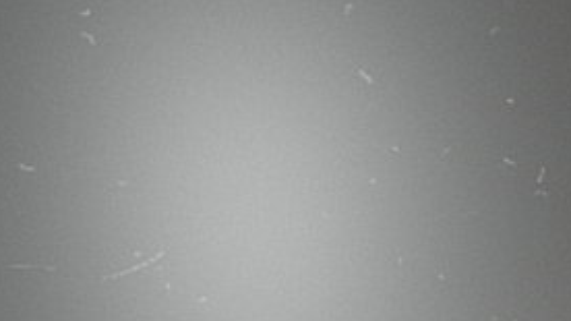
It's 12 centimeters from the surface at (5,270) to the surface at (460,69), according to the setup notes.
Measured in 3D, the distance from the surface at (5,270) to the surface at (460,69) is 12 centimeters.
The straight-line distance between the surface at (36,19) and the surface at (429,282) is 13.4 centimeters.
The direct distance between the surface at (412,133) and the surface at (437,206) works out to 3 centimeters.
